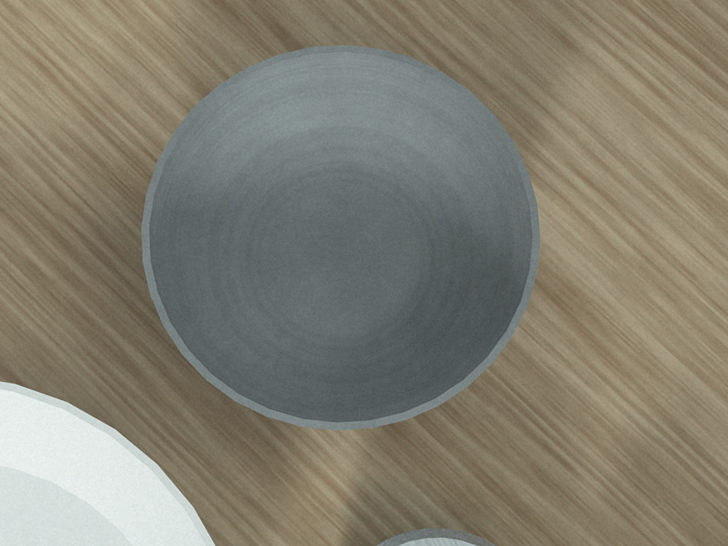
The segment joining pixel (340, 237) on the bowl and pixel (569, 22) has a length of 13.6 centimetres.
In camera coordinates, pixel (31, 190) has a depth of 73.8 centimetres.
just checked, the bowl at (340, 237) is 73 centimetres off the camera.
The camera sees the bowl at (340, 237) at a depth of 73 centimetres.
